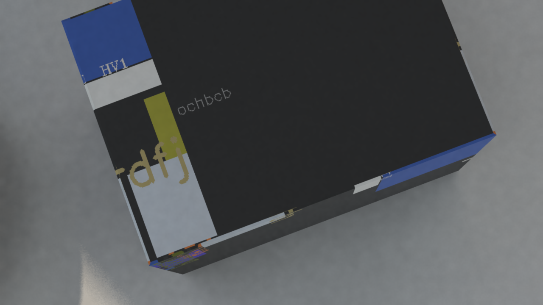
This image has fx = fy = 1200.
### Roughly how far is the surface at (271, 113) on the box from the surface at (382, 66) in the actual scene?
Approx. 3.5 centimetres.

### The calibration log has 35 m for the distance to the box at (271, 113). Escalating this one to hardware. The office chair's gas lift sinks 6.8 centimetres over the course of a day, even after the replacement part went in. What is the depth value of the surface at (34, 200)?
Approx. 44.4 centimetres.

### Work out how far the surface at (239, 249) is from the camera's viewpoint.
Approx. 41.8 centimetres.

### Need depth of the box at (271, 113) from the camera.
About 35.1 centimetres, going by the photo. Is 35 m a typo?

